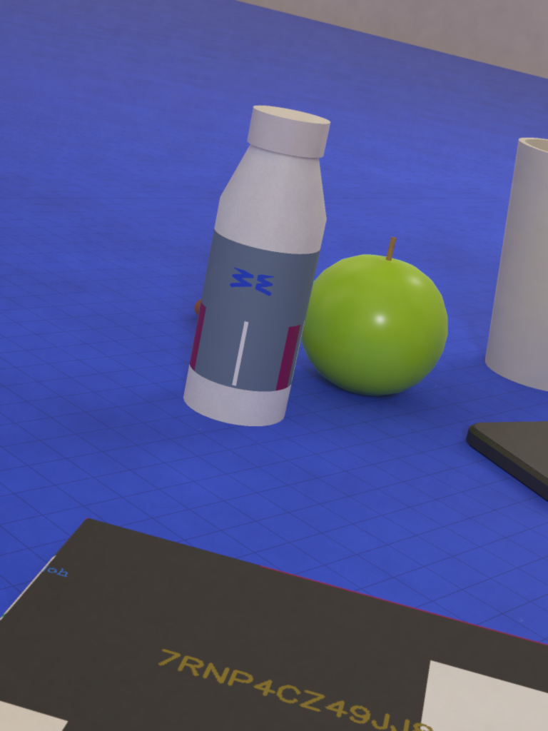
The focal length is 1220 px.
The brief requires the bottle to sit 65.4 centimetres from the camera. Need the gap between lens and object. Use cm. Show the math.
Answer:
True span ≈ 4.2 cm
Endpoints: (209, 256), (314, 277)
Span in pixels = √((314 - 209)² + (277 - 256)²) = 107 px
Depth = focal length · true span / span in pixels = 1220 · 4.2 / 107 = 47.9 cm
